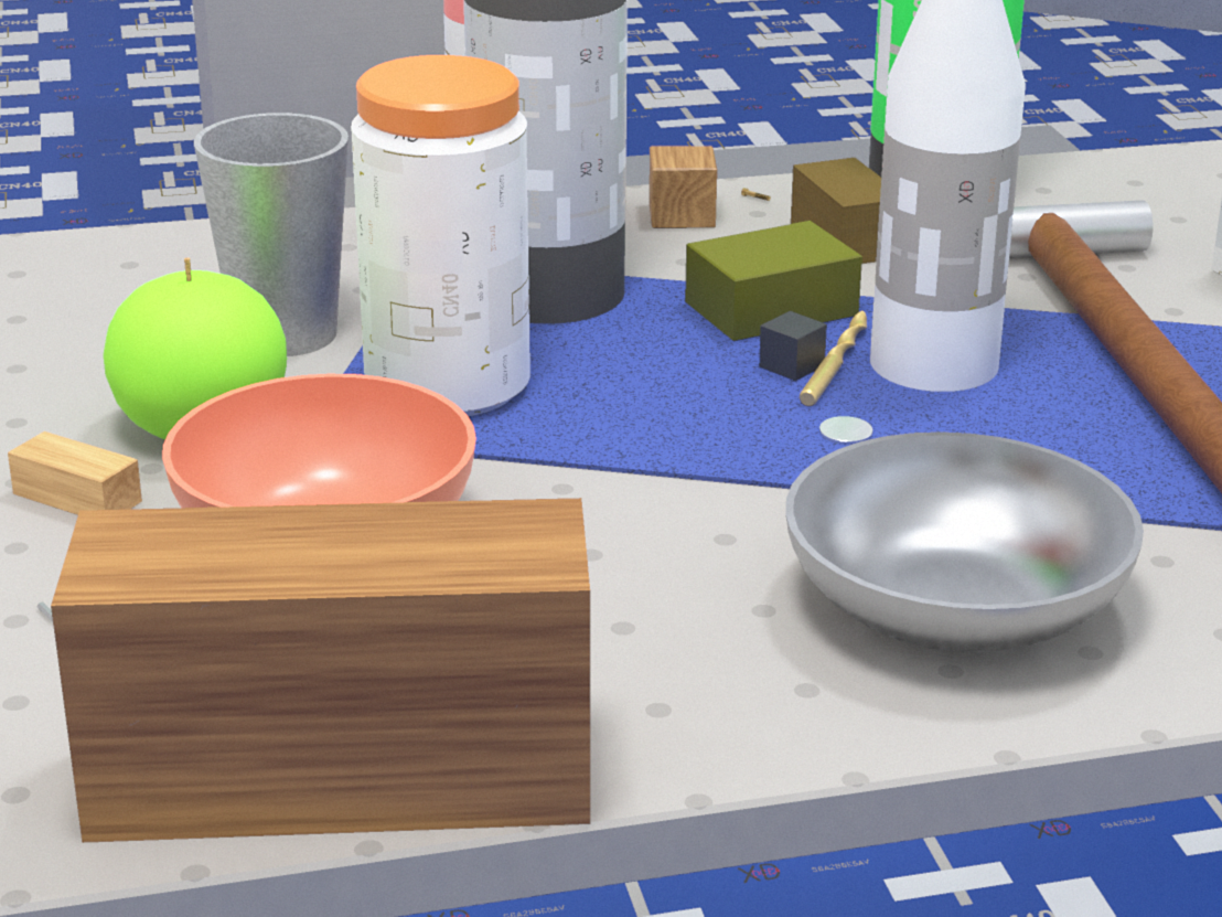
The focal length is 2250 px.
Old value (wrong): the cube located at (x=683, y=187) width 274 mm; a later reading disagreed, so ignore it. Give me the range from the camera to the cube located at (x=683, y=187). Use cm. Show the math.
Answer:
Physical span ≈ 3.5 cm
Edge pixels: (650, 187), (716, 187)
Span in the image = 716 - 650 = 66 px
Depth = focal length · physical span / span in the image = 2250 · 3.5 / 66 = 119.3 cm
